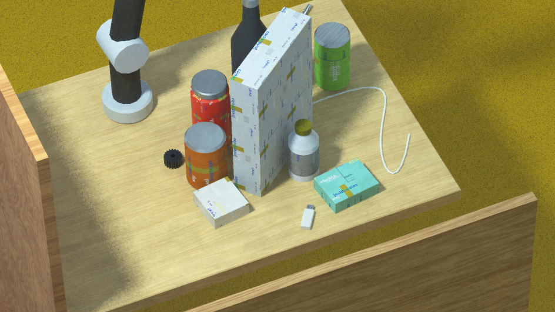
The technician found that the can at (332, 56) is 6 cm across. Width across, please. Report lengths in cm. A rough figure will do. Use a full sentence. In reality, the can at (332, 56) is 6 cm wide.
